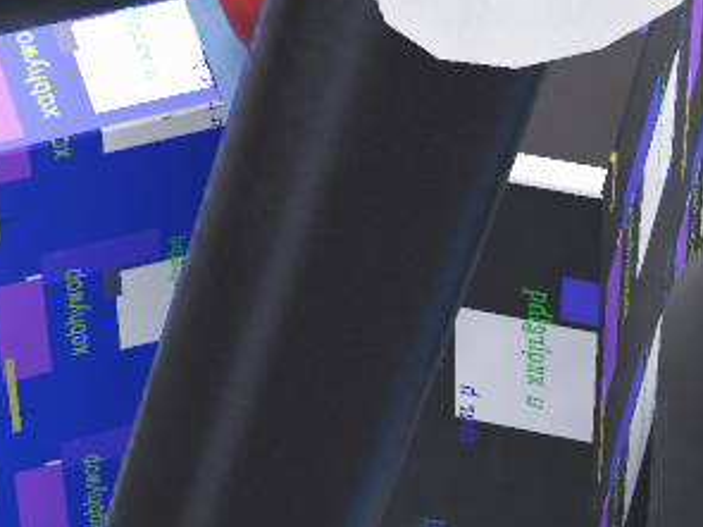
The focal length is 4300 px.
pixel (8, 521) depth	1034 mm.
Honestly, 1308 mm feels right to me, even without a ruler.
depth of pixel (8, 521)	1034 mm.
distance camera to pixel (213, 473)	708 mm.
